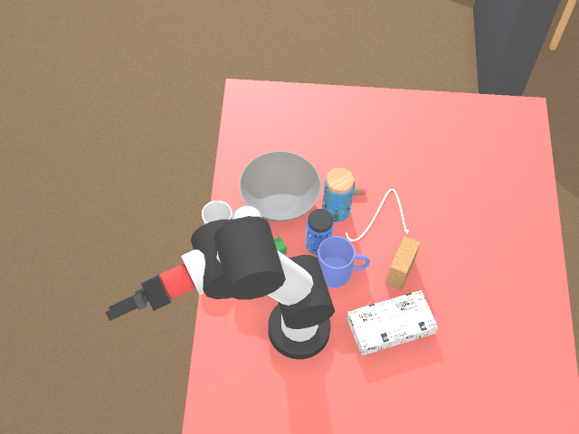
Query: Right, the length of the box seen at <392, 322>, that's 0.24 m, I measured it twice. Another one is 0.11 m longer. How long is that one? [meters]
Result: 0.35
